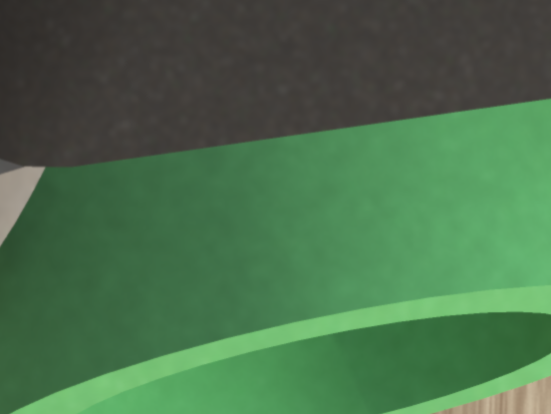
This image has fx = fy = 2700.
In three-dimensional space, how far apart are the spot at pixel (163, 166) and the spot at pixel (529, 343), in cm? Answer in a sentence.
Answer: As the crow flies, the spot at pixel (163, 166) to the spot at pixel (529, 343) is 8.4cm.
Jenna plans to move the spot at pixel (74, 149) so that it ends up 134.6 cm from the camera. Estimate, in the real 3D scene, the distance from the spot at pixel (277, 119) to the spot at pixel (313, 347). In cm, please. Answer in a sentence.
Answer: A string stretched from the spot at pixel (277, 119) to the spot at pixel (313, 347) would measure 17.9cm.
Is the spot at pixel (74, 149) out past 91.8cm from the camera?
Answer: nope
